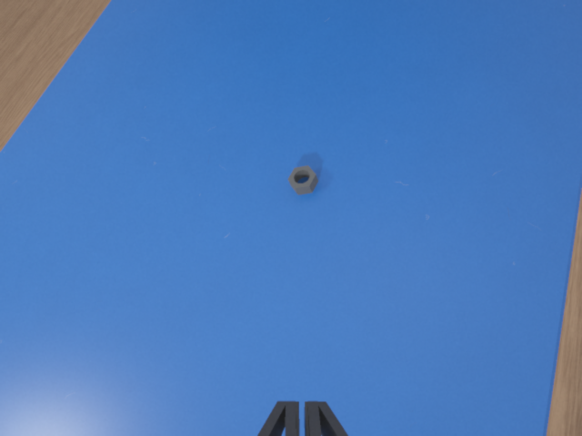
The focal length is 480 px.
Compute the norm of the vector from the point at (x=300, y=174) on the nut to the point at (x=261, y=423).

0.181m

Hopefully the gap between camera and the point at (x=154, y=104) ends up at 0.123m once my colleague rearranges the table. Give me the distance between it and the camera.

0.465m

